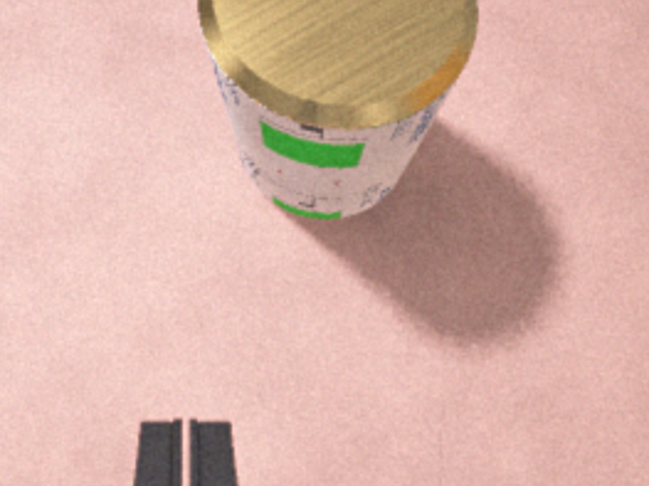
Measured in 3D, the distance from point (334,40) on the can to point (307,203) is 94 mm.
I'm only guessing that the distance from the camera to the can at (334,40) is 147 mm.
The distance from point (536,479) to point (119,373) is 169 mm.
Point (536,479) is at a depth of 263 mm.
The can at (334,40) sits 156 mm from the camera.
